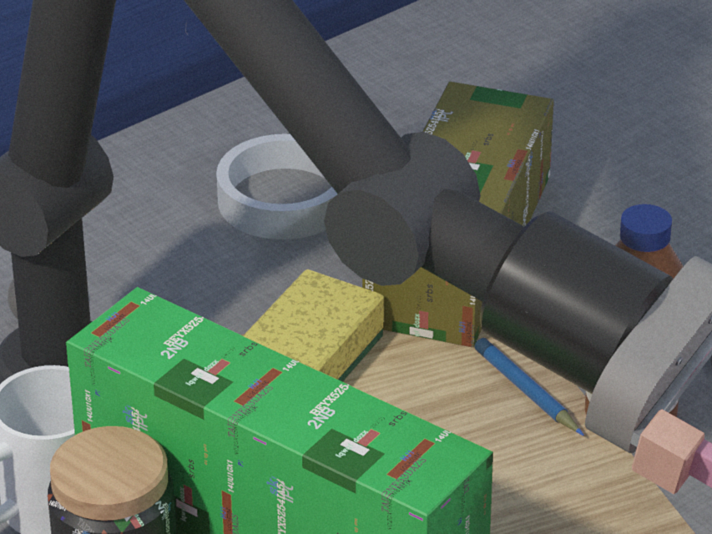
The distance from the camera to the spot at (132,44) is 6.6 feet.
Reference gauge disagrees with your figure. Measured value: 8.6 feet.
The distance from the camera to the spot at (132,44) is 8.6 feet.
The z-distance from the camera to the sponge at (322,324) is 7 feet.
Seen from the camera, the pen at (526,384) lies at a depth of 6.9 feet.
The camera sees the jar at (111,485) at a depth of 5.8 feet.
